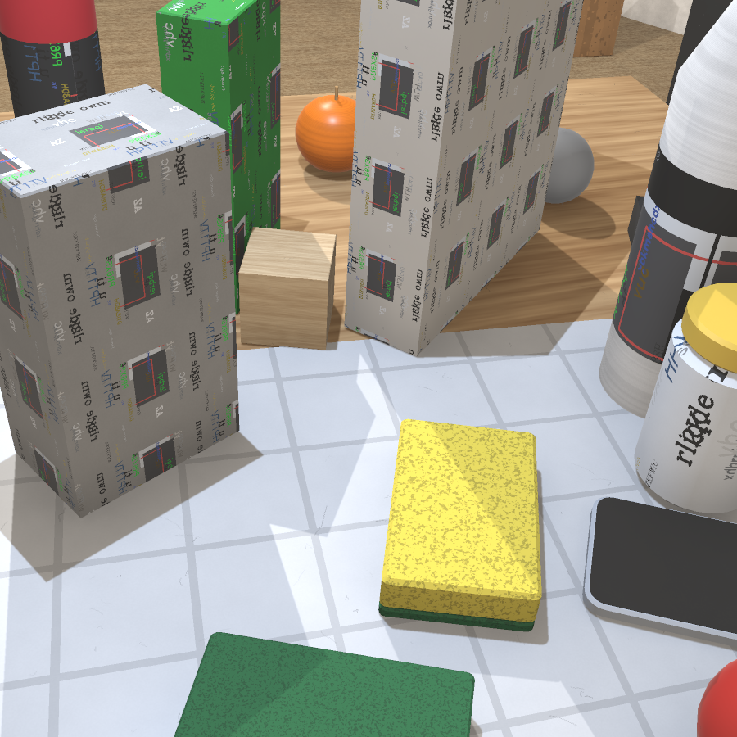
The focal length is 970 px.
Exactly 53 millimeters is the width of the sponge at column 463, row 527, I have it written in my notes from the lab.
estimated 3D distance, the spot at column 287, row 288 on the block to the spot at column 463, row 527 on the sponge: 142 millimeters
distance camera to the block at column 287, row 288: 419 millimeters
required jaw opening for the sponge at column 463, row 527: 53 millimeters
